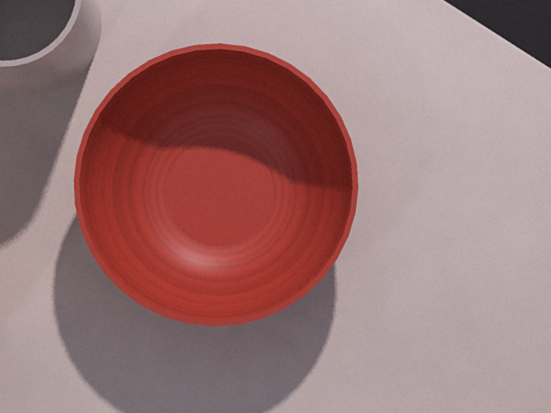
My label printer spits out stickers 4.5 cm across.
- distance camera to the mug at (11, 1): 94 cm
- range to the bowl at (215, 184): 93 cm
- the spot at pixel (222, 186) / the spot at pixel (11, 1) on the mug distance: 16 cm
